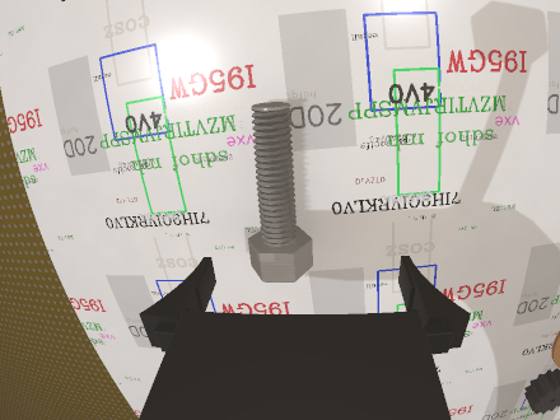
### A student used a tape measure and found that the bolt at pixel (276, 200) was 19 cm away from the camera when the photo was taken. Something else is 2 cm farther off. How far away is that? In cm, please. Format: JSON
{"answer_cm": 21}

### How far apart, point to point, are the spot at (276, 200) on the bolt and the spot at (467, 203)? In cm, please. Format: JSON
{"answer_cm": 11.5}

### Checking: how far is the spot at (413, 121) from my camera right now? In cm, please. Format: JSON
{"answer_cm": 18.7}

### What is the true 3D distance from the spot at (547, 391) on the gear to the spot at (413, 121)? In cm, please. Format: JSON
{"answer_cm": 27.7}

